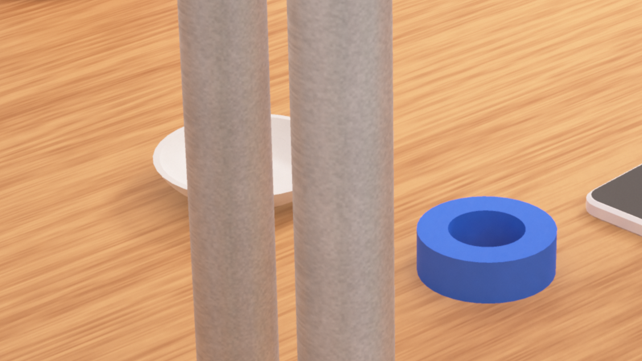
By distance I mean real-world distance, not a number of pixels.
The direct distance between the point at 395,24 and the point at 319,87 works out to 0.6 m.
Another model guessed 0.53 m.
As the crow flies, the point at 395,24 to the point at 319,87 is 0.6 m.
